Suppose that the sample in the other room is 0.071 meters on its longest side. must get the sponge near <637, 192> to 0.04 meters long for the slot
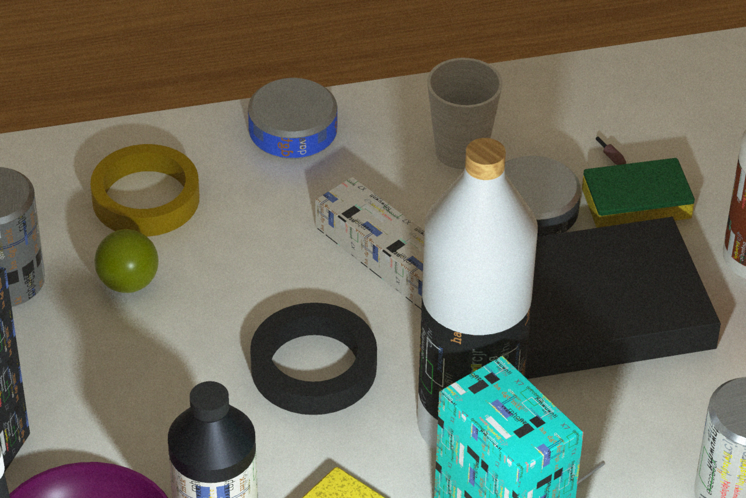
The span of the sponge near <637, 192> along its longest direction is 0.1 meters.
